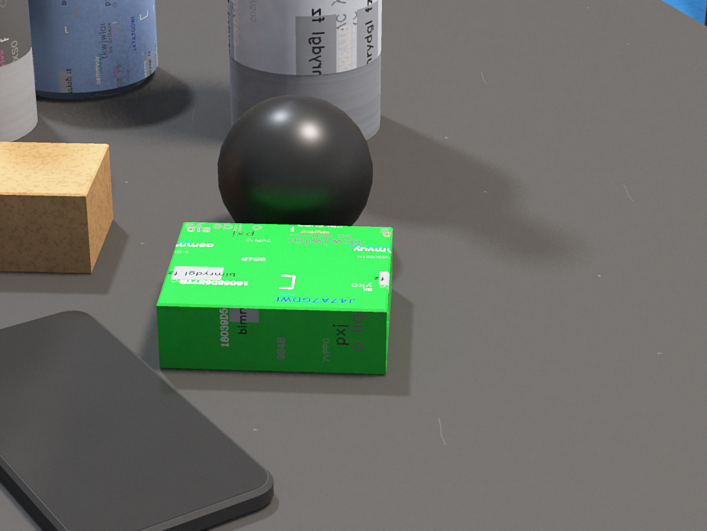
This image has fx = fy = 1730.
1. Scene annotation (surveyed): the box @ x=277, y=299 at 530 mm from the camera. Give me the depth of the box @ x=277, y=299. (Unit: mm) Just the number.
530
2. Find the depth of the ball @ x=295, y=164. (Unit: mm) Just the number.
580
